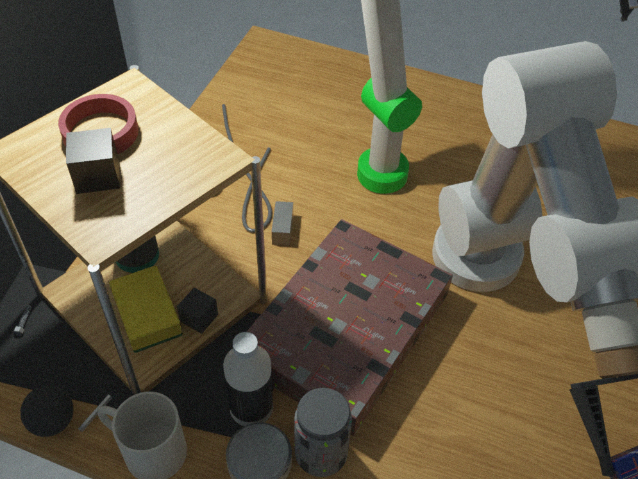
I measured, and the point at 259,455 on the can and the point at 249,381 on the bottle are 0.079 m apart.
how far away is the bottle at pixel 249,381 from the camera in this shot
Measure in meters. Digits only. 0.695
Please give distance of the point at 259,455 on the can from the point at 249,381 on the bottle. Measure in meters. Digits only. 0.079
